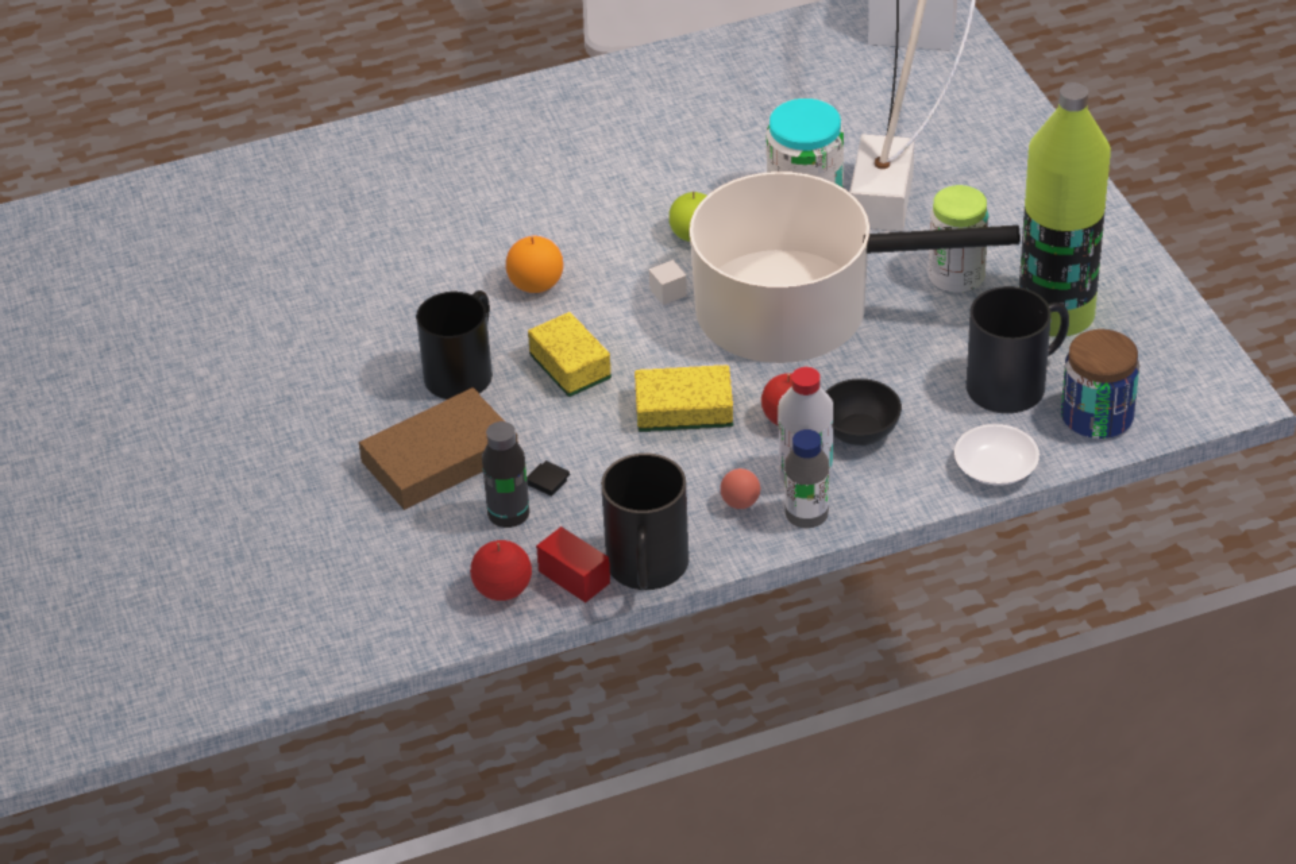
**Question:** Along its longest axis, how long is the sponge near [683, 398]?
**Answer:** About 0.1 meters.

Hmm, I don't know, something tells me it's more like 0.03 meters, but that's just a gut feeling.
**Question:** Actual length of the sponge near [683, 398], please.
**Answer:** About 0.1 meters.

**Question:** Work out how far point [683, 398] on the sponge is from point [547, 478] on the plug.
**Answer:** About 0.18 meters.

